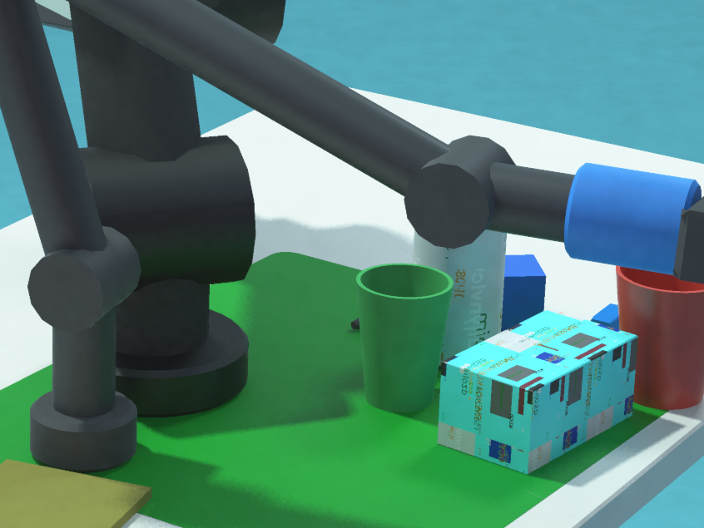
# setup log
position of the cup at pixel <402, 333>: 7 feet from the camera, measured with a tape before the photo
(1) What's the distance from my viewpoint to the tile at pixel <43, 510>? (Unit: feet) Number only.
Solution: 6
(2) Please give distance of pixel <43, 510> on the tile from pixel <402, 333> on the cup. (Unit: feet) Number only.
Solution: 1
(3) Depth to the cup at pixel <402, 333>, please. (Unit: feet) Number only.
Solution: 7
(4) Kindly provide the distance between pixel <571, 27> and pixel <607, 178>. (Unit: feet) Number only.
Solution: 14
